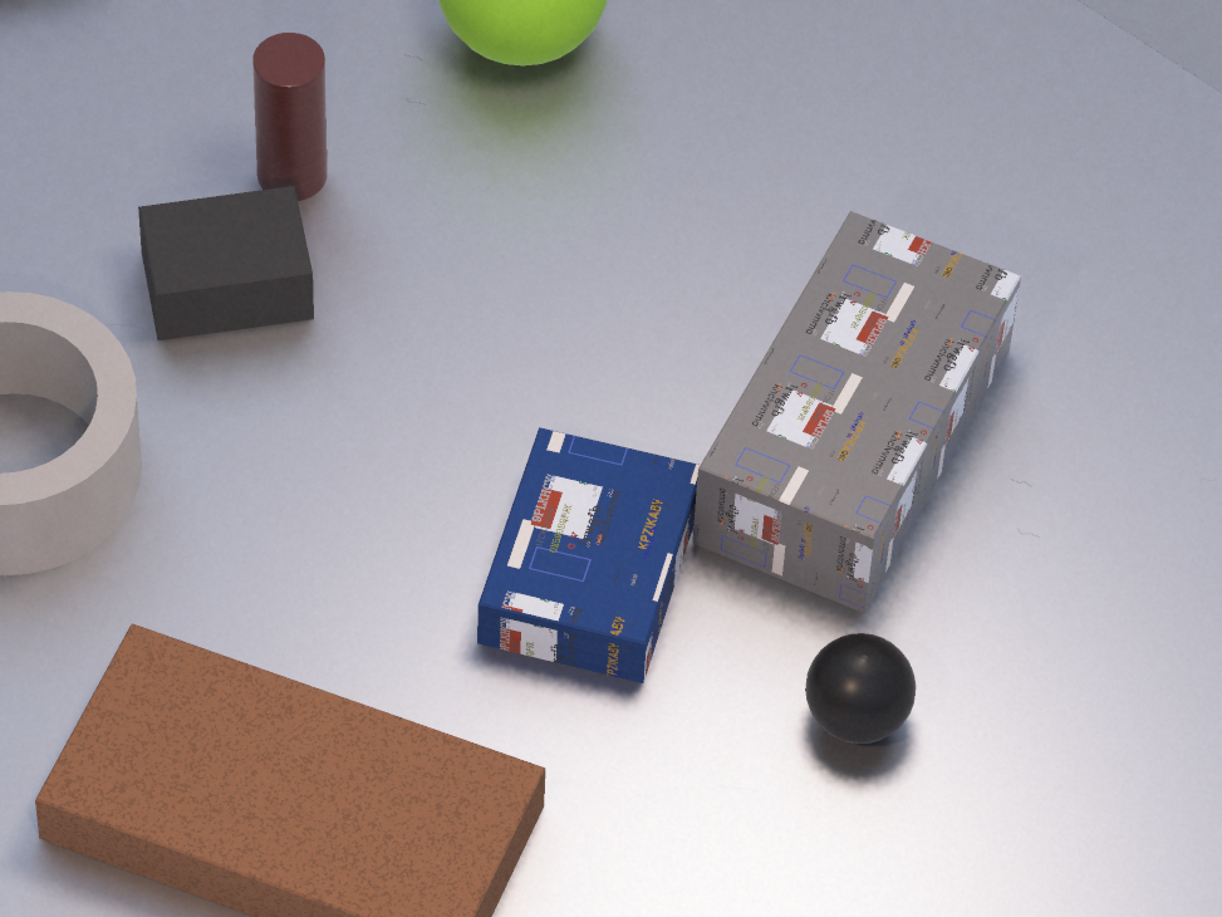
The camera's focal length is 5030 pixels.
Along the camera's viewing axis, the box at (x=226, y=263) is 2.07 m out.
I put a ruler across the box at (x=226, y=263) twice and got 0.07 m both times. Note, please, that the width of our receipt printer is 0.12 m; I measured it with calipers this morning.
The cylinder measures 0.03 m across.
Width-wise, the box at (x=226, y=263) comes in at 0.07 m.
